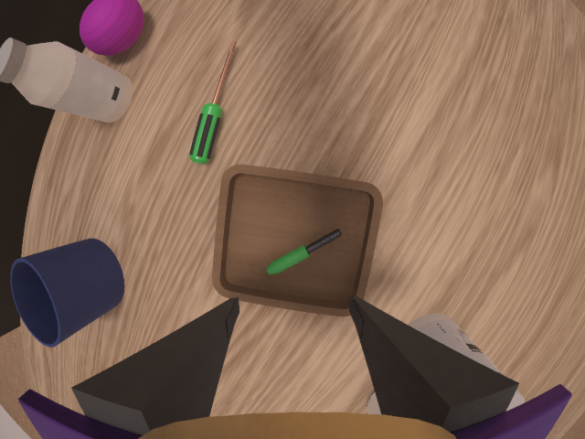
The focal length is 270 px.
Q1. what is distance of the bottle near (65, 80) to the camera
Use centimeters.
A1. 13 centimetres

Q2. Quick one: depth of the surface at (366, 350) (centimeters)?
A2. 9.5 centimetres

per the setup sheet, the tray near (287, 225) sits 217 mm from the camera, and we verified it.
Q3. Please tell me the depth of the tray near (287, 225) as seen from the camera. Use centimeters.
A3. 21.7 centimetres

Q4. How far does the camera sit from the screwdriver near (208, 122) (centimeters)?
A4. 19.7 centimetres

